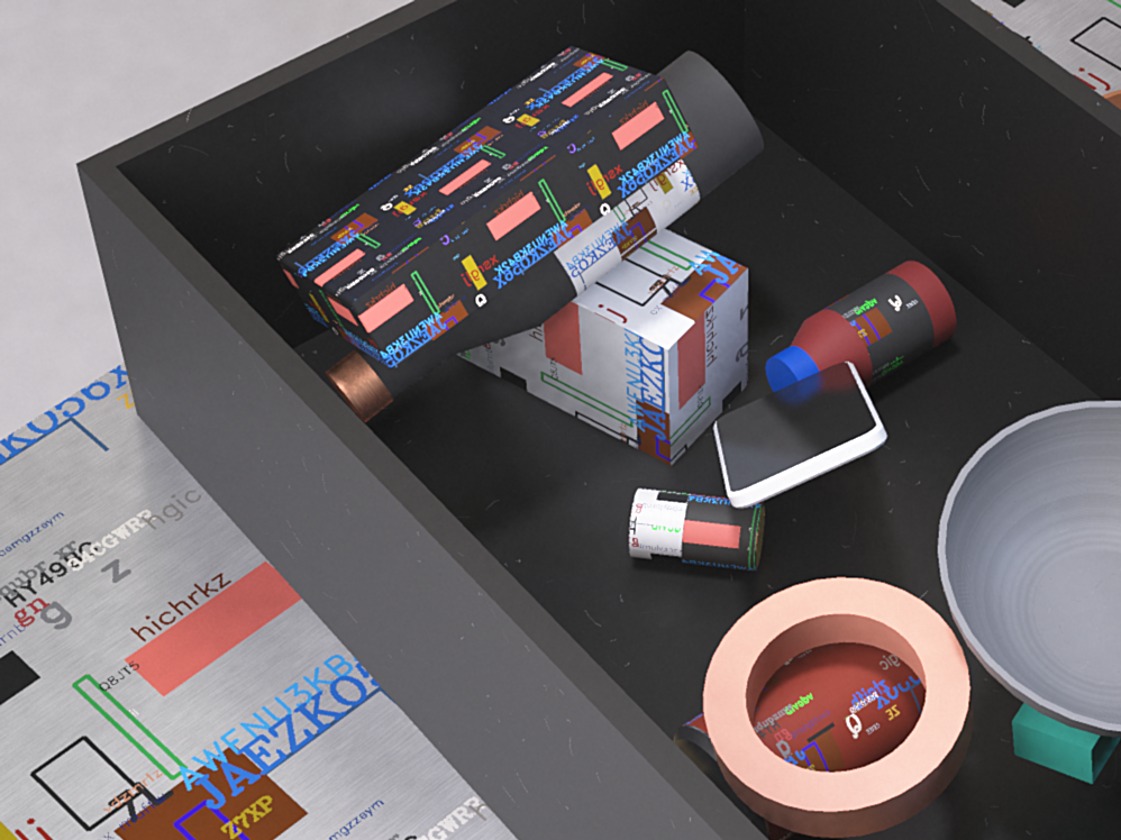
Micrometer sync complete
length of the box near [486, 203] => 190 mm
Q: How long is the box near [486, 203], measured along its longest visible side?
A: It's 190 mm long.
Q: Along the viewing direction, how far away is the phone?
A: 1233 mm.
